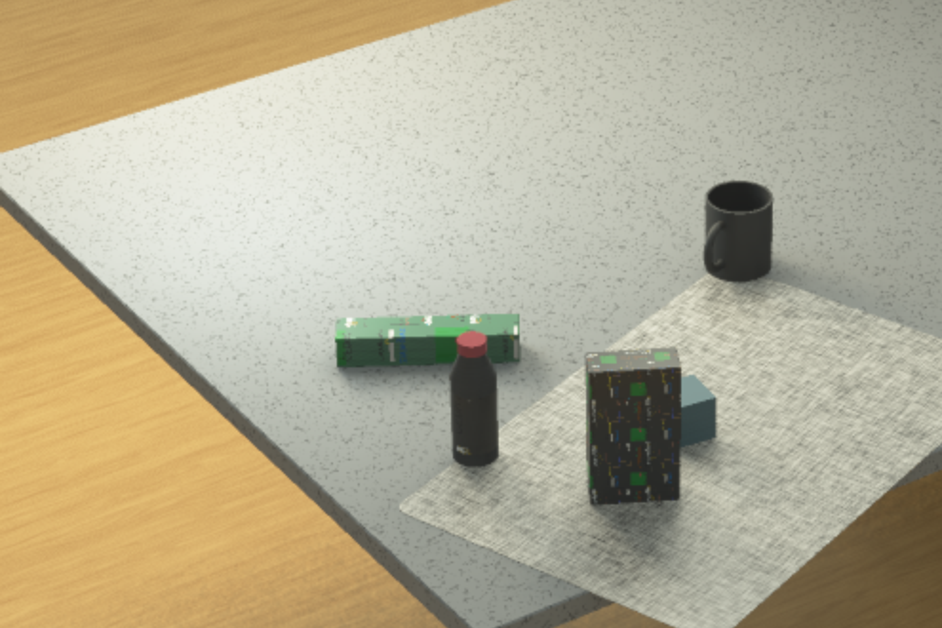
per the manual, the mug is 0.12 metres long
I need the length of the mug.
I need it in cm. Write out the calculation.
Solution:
Actual size: about 12.0 cm, as given
So the length is 12.0 cm.
